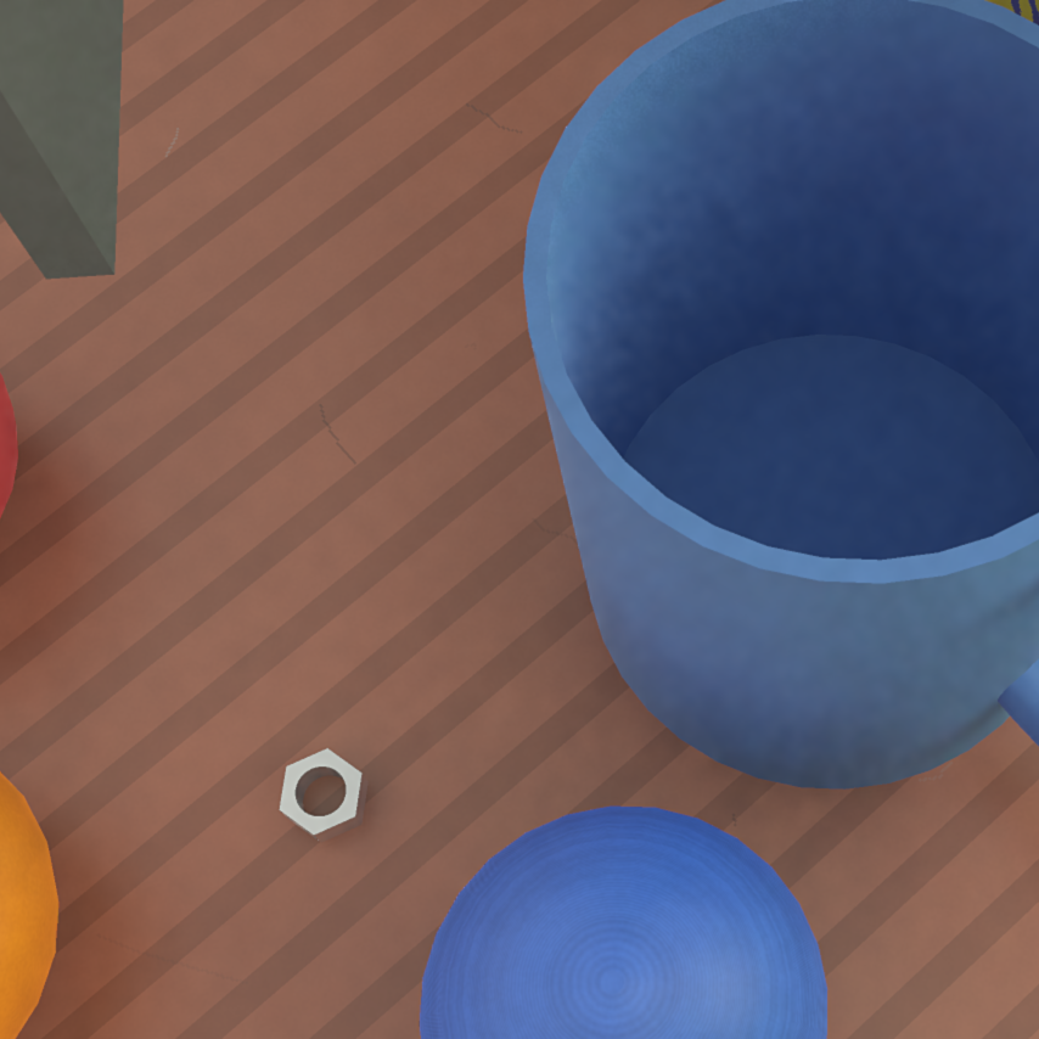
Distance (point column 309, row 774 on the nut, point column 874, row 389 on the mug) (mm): 120
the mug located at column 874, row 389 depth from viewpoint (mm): 384
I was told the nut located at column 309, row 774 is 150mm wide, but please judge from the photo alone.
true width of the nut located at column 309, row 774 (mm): 16
